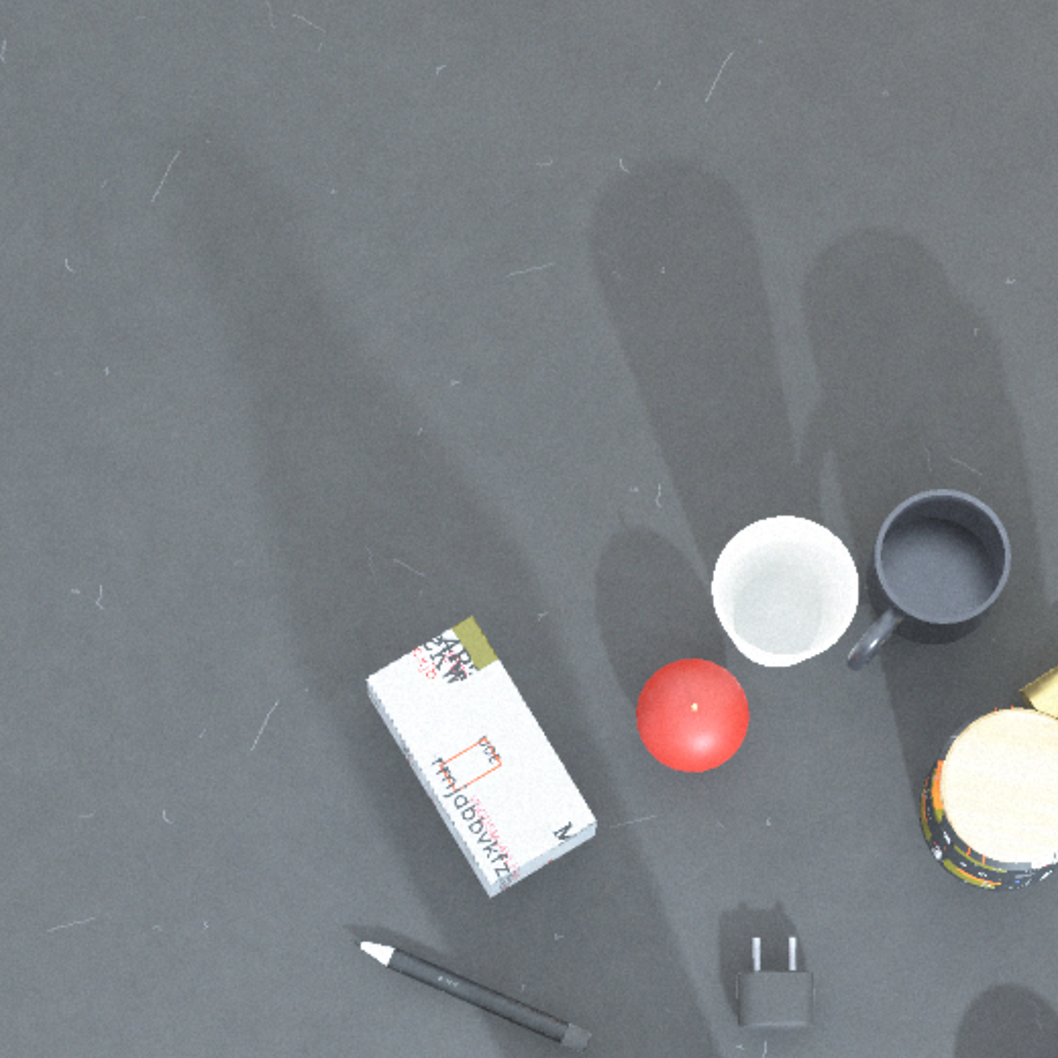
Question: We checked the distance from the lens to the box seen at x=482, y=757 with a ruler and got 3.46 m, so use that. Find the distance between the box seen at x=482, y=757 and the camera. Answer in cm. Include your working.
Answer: Distance from the camera ≈ 346.0 cm (given)
There's nothing to calculate: the depth is 346.0 cm.
